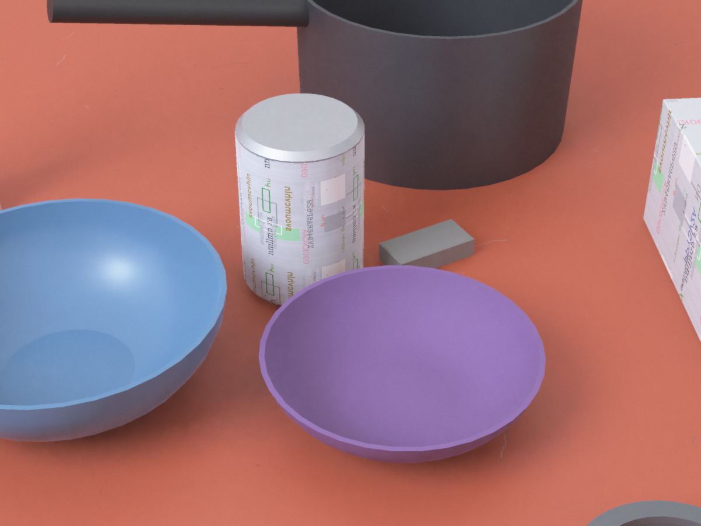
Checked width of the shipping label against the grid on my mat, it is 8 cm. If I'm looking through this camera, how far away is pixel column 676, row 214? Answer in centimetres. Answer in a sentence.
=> Pixel column 676, row 214 has a depth from the camera of 78 cm.
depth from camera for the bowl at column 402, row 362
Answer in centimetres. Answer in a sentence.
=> The depth at the bowl at column 402, row 362 is 72 cm.
